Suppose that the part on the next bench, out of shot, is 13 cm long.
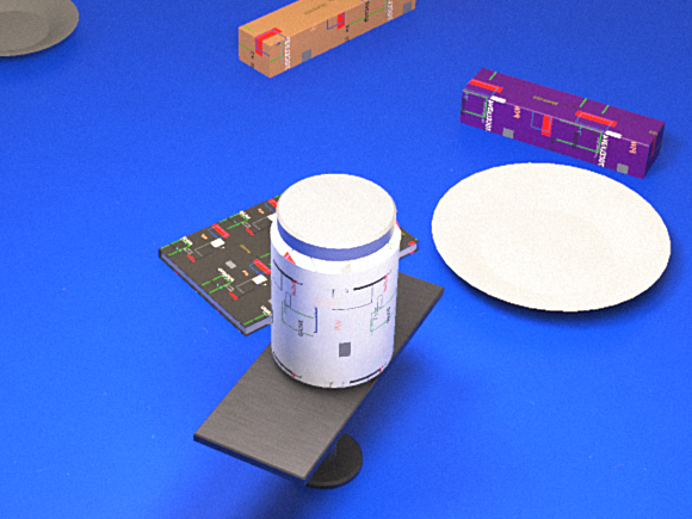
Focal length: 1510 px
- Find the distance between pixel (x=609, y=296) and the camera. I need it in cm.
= 125.2
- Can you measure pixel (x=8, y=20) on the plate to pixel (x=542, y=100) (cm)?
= 57.1
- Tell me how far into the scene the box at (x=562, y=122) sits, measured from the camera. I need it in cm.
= 141.5
